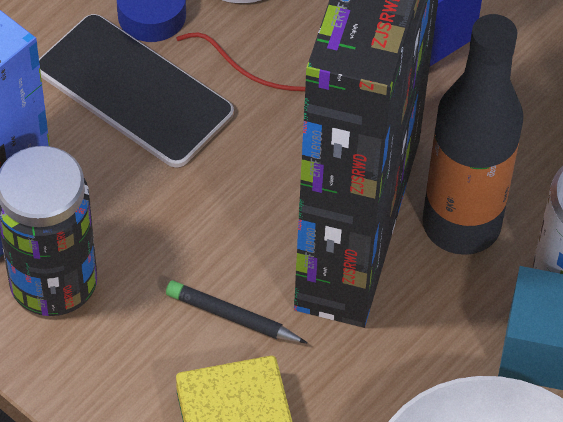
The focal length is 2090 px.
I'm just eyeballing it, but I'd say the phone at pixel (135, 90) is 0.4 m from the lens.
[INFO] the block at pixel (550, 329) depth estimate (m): 1.5
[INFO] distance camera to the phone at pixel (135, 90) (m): 1.6
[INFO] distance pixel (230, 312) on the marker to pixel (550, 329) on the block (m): 0.2
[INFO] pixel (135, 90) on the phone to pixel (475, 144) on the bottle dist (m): 0.3
